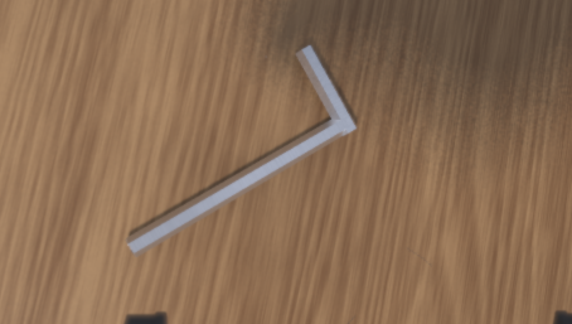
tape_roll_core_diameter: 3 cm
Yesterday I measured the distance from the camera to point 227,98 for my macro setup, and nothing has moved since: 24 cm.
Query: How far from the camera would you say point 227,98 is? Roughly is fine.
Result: 24 cm
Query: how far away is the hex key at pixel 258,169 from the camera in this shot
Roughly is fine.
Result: 23 cm
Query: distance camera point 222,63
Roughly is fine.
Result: 24 cm
